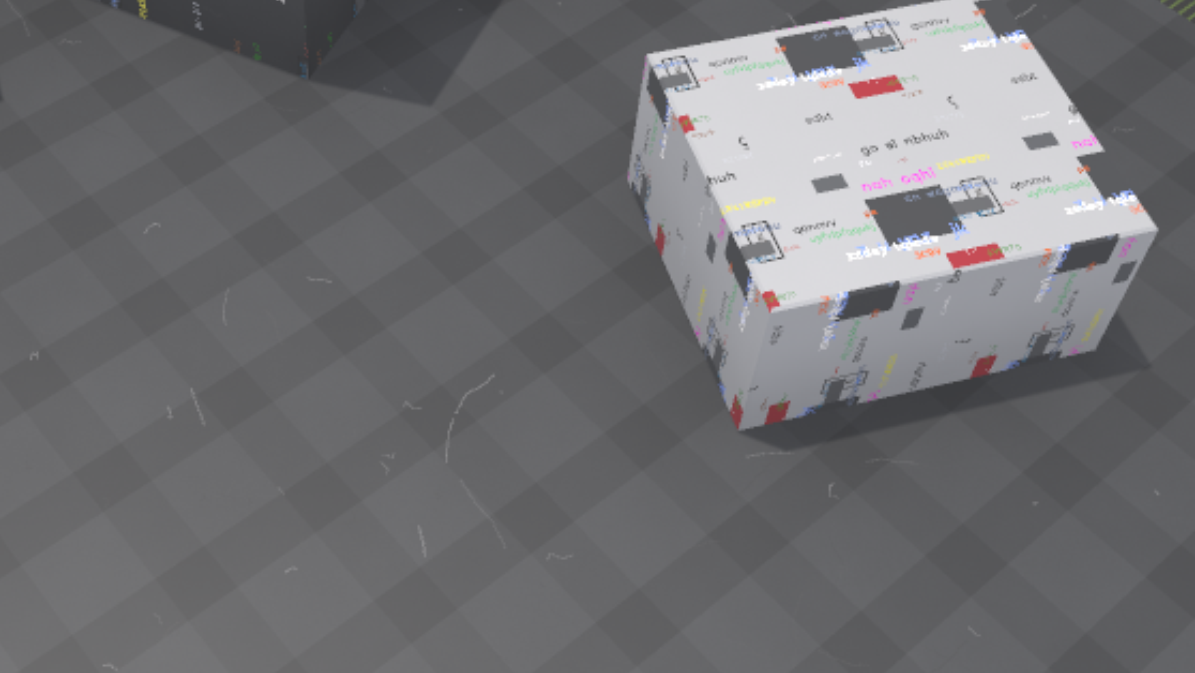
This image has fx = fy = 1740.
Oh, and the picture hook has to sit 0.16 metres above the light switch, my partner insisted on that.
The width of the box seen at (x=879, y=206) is 0.112 metres.
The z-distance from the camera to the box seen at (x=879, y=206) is 0.416 metres.
